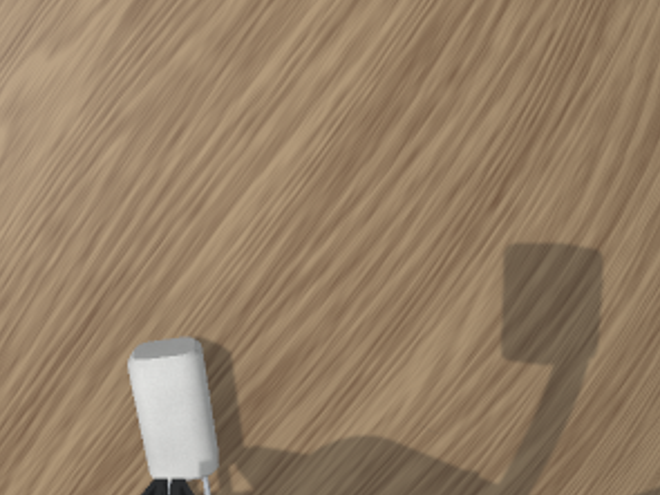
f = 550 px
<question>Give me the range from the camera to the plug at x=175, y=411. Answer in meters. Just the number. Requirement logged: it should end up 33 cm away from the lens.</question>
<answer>0.165</answer>
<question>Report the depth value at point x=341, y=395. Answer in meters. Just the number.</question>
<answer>0.201</answer>
